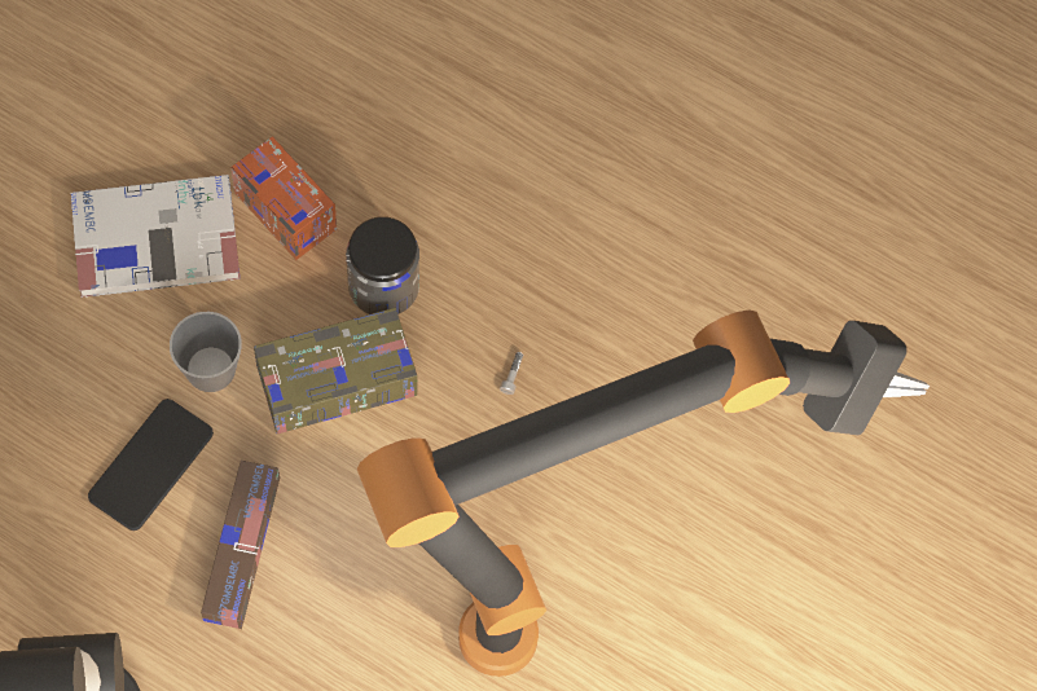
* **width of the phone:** 0.08 m.
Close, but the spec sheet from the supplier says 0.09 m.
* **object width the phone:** 0.09 m.
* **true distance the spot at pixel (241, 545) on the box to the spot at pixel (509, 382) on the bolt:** 0.46 m.
